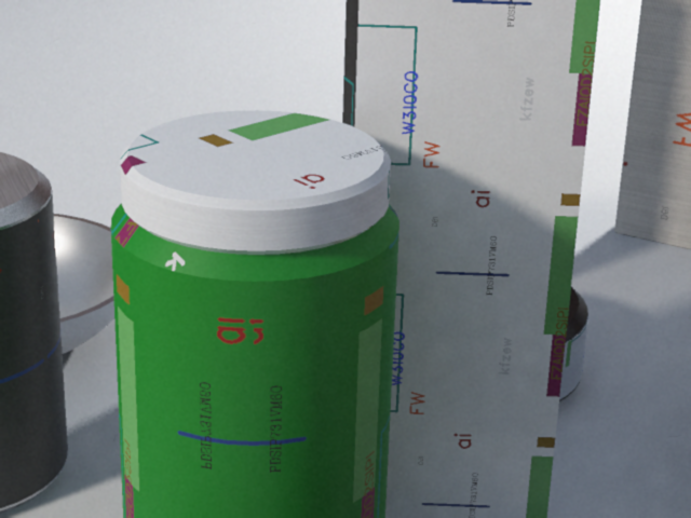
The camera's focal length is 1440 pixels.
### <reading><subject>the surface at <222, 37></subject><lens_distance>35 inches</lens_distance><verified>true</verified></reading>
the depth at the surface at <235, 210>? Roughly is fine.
Approx. 12 inches.

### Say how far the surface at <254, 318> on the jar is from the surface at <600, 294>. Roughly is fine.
Approx. 11 inches.

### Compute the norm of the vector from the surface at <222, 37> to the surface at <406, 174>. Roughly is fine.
Approx. 21 inches.

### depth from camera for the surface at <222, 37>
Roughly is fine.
35 inches.

